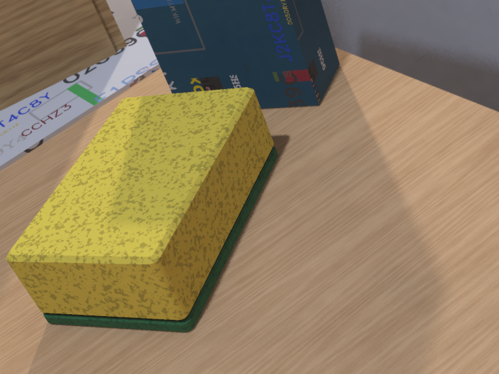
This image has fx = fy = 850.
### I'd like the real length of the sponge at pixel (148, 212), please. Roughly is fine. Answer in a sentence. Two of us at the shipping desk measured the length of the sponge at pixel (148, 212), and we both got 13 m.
That 13 m doesn't fit this picture. I'd estimate 13 centimeters.

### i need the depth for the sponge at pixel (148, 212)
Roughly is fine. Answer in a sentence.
I'd estimate 34 centimeters.

